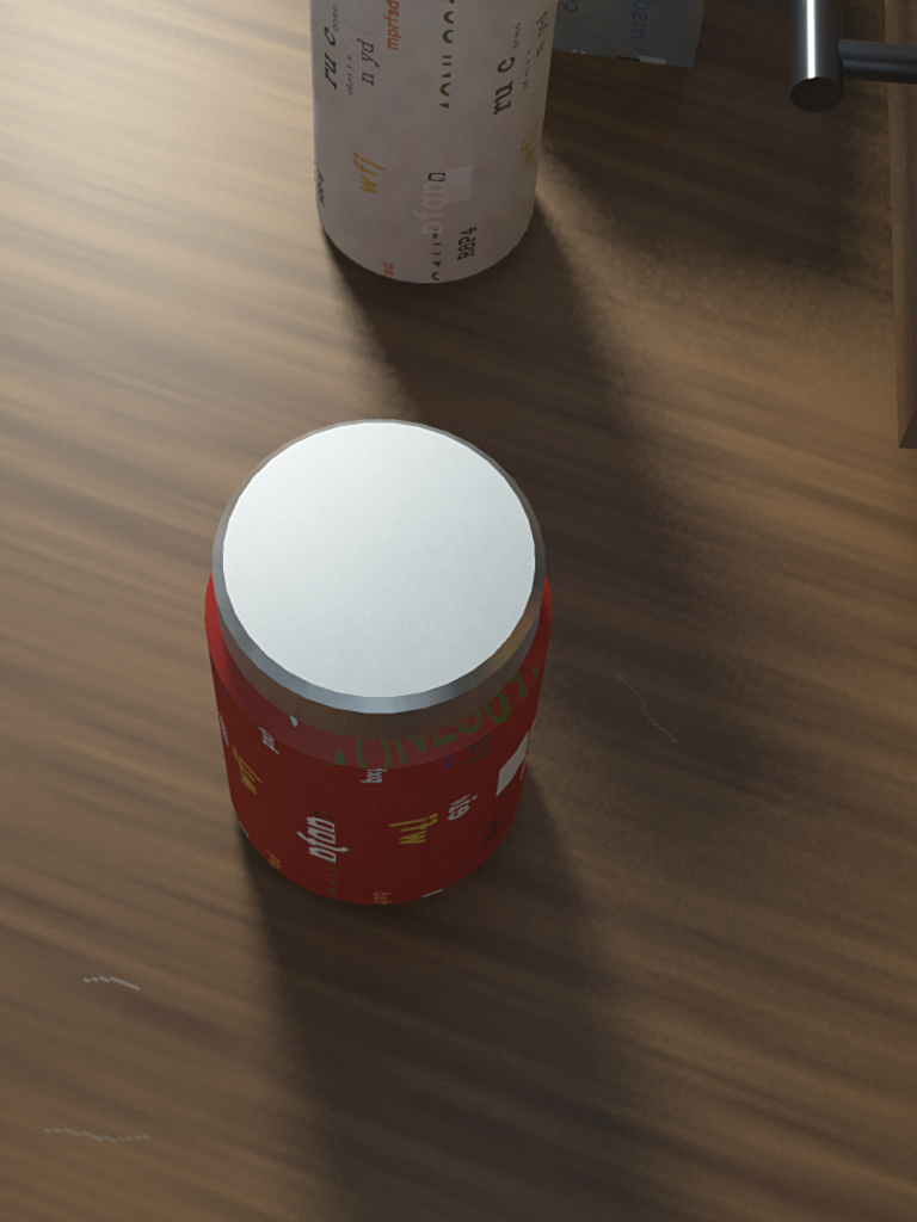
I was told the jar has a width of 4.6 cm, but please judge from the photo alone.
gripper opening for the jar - 6 cm
